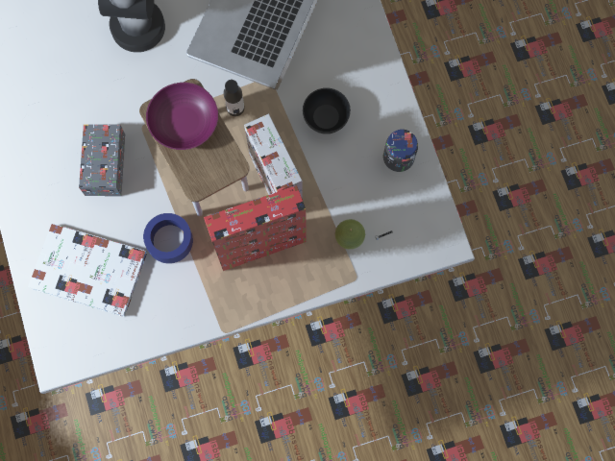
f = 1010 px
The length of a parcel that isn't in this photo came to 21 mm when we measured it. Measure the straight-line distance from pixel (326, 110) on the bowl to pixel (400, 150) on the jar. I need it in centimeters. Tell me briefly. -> Approximately 24cm.
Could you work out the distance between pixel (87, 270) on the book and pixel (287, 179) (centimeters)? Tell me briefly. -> It comes to 52cm.
